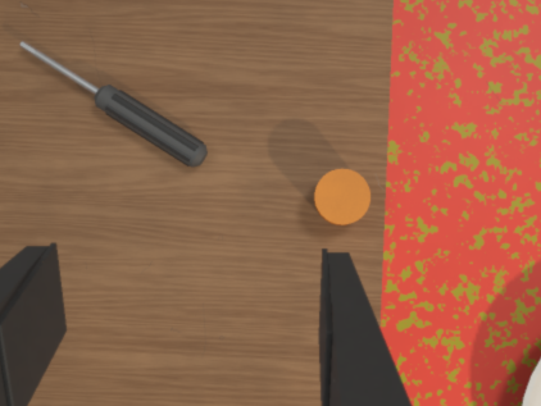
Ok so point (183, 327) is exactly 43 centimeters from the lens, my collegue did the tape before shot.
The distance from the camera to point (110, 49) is 44 centimeters.
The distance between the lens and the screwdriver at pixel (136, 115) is 42 centimeters.
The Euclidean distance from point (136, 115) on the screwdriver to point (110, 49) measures 5 centimeters.
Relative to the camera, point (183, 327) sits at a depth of 43 centimeters.
